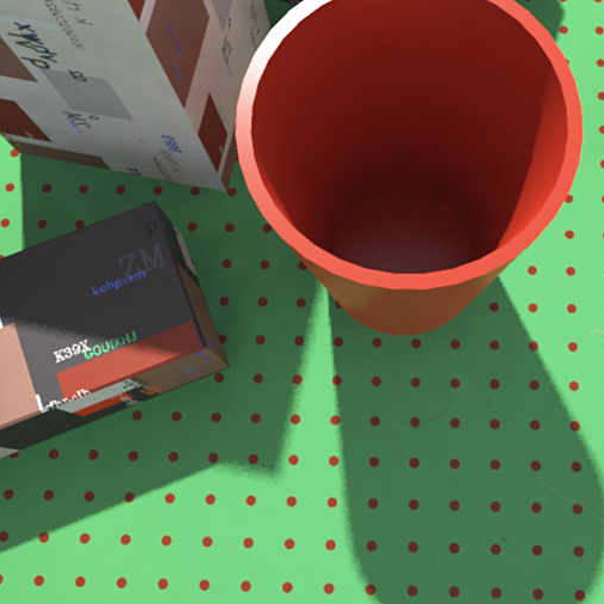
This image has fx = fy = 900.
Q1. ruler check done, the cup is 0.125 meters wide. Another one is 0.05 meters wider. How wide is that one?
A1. That comes to 0.175 meters.

